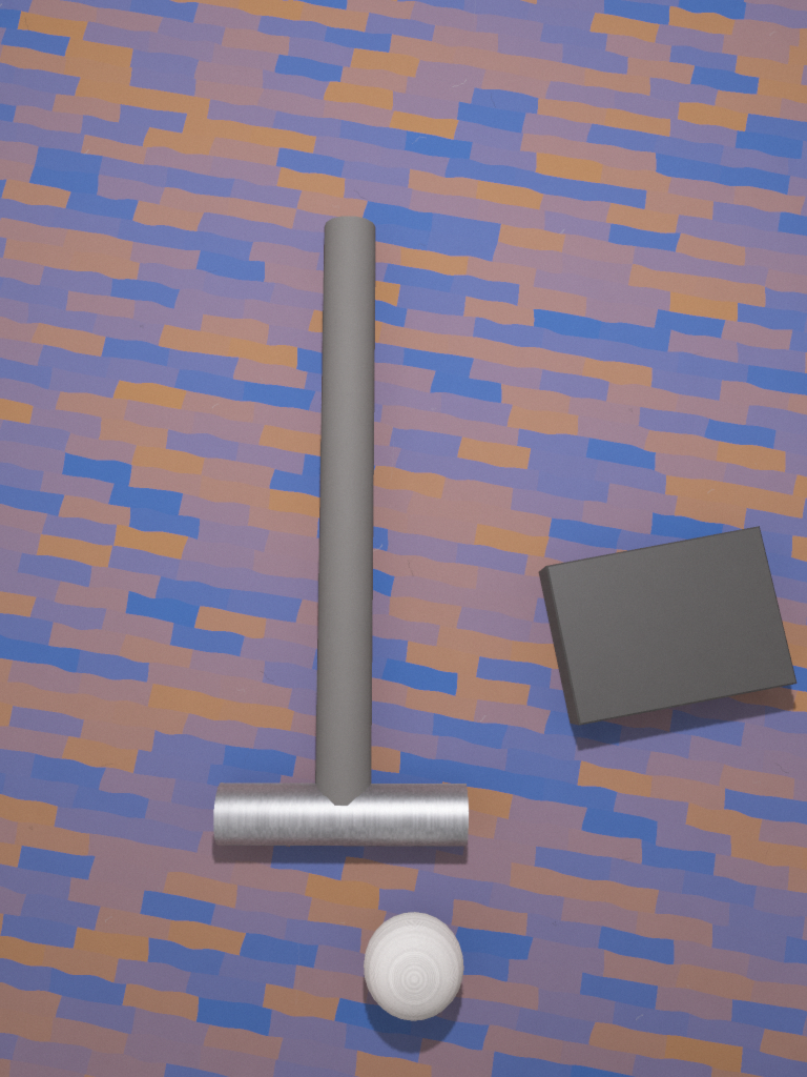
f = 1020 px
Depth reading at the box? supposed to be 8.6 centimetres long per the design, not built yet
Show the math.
True size ≈ 10.1 cm
Edge pixels: (554, 647), (778, 604)
Size in pixels = √((778 − 554)² + (647 − 604)²) = 228 px
Distance = focal length × true size ÷ size in pixels = 1020 × 10.1 ÷ 228 = 45.2 cm
